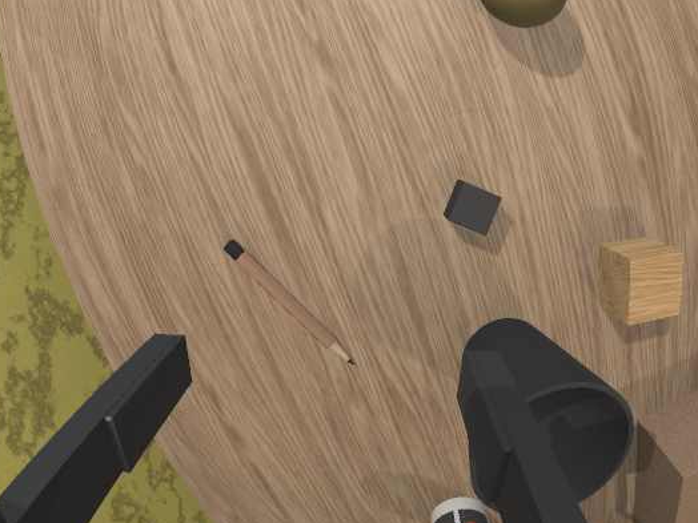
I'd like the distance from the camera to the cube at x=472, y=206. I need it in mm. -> 241
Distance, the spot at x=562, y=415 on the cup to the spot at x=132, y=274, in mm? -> 323
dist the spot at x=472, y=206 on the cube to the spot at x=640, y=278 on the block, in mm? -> 118
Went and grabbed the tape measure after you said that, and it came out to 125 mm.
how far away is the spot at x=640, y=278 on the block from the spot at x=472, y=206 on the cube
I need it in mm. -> 125
